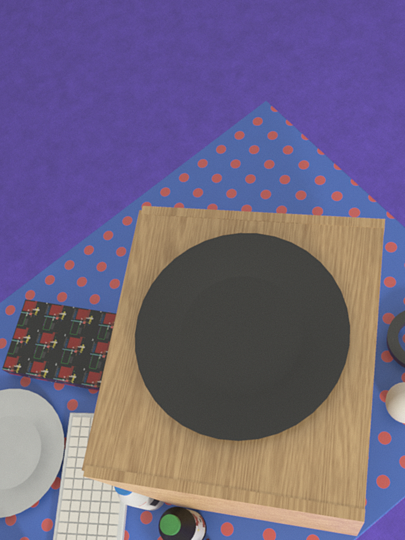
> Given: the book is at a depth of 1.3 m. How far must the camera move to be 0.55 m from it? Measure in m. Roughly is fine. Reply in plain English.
That would be 0.75 m.
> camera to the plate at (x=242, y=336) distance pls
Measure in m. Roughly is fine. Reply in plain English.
It's 0.77 m away.
